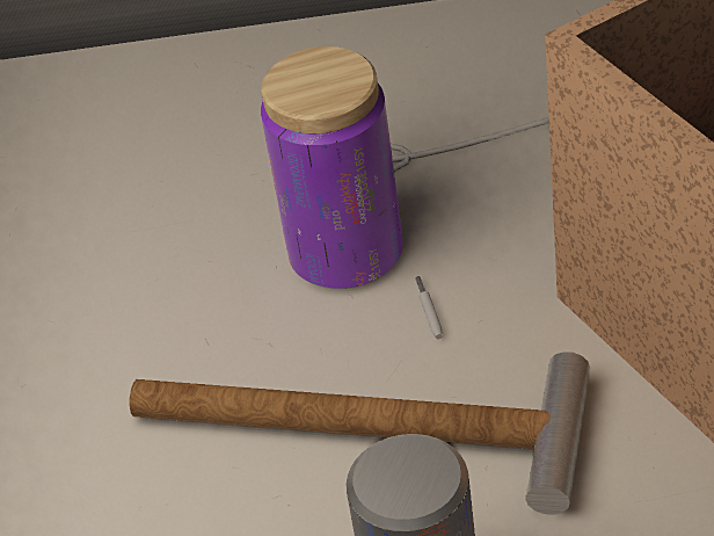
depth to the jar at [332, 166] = 1.156 m
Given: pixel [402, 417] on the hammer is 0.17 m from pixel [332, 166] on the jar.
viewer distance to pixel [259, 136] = 1.384 m
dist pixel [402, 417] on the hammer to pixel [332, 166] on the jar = 0.17 m
